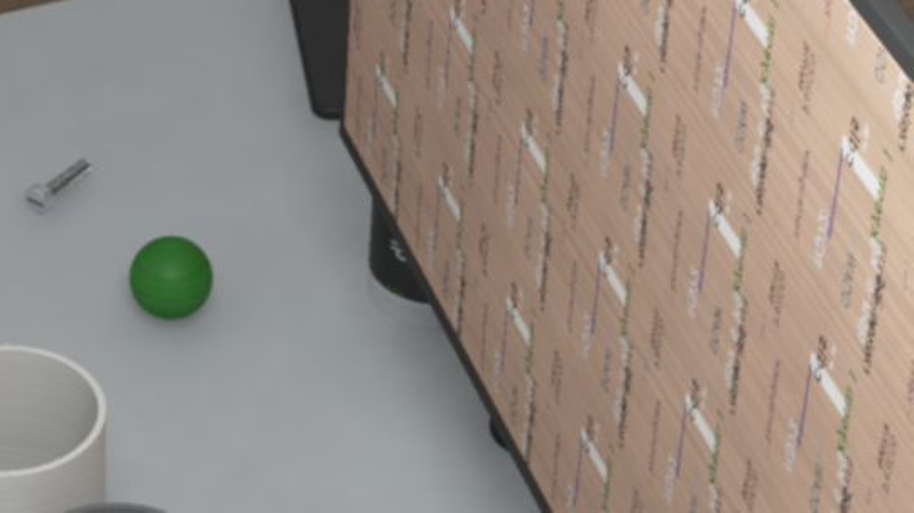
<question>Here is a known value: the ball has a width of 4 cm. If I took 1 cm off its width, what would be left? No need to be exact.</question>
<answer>3 cm</answer>
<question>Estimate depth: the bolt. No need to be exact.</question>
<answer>182 cm</answer>
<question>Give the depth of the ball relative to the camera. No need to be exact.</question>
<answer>174 cm</answer>
